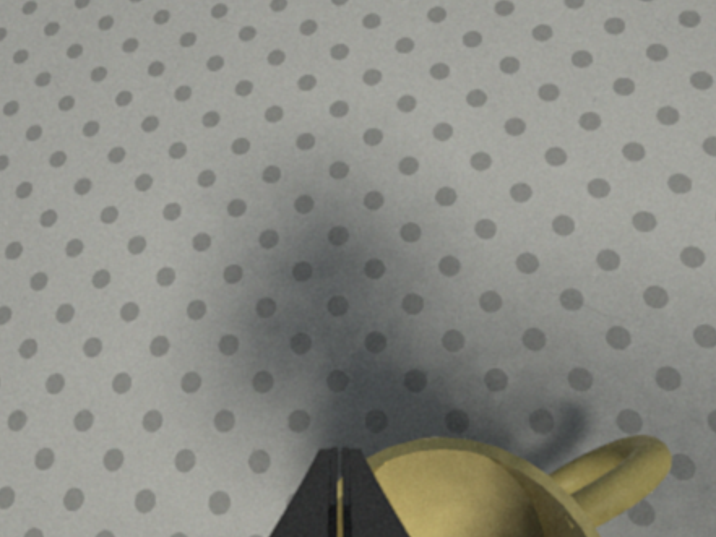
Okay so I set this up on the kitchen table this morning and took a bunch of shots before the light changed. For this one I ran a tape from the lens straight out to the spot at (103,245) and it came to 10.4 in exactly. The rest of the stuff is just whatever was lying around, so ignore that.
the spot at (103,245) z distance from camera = 10.4 in
